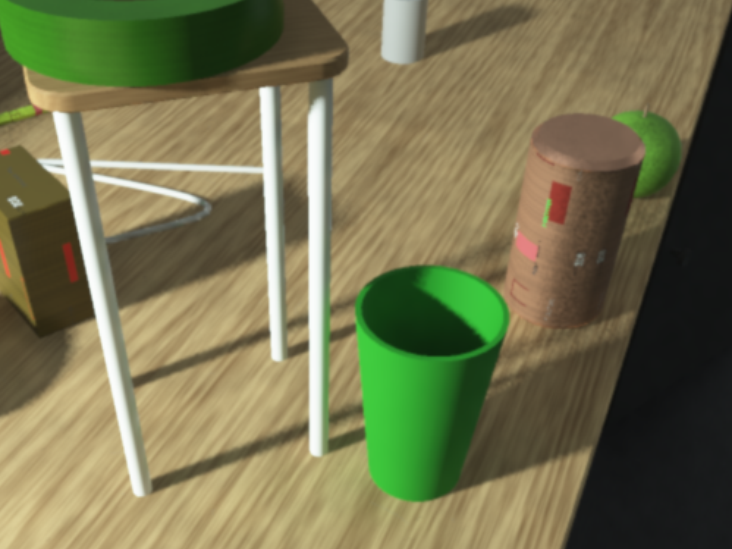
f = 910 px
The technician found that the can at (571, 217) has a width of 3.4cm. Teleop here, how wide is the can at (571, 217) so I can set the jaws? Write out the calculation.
Real span = 3.4 cm (as stated)
Answer: 3.4 cm
